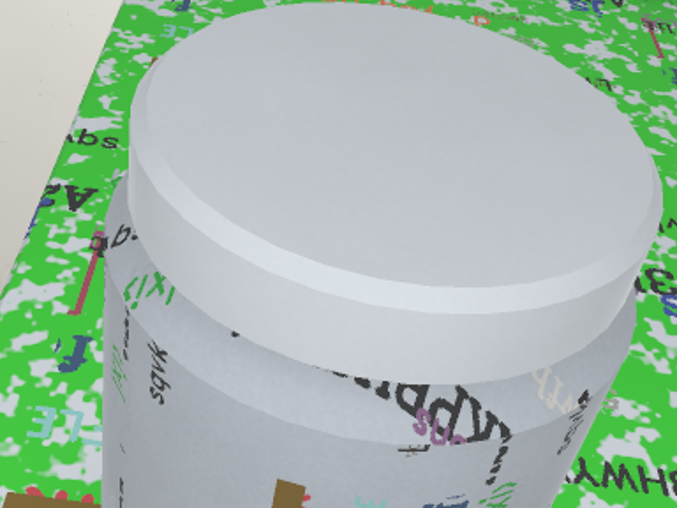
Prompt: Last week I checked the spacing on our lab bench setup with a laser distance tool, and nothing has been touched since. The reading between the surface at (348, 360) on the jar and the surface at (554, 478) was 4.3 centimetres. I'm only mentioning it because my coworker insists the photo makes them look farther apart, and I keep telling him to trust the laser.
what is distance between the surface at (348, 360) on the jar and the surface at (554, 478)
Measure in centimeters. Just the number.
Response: 4.3

